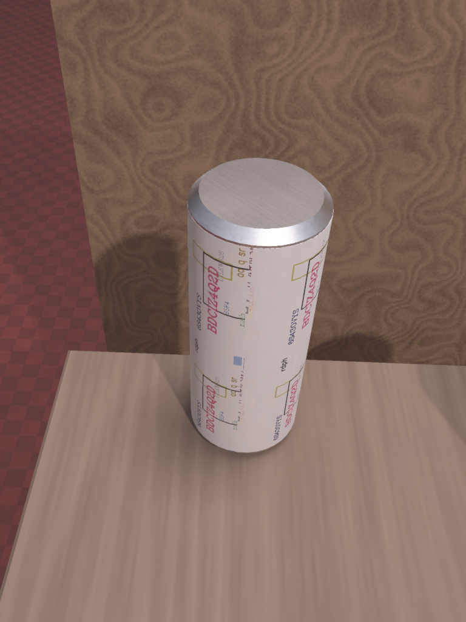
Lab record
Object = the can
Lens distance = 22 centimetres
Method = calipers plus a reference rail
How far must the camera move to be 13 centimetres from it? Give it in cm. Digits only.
9
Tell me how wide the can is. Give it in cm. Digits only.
5.2
